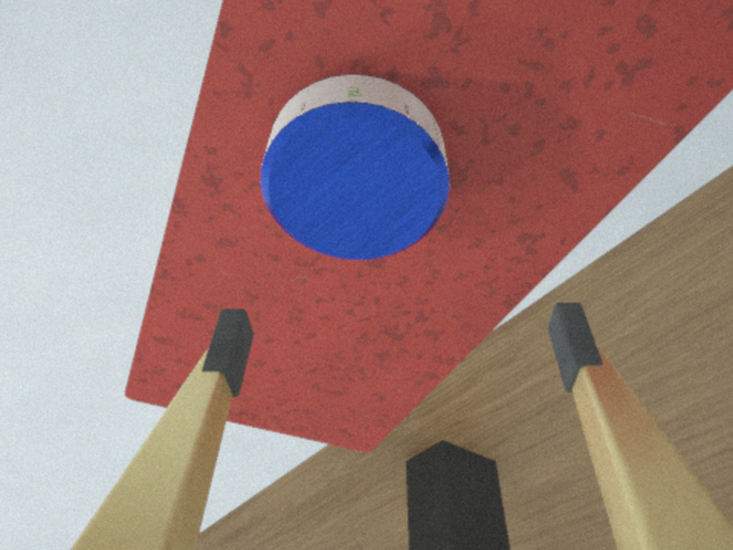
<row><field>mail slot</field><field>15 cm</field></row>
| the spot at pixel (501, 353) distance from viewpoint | 150.7 cm |
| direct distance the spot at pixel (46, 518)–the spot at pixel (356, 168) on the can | 61 cm |
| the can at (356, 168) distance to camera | 22 cm |
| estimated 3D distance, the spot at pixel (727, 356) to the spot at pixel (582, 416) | 173.7 cm |
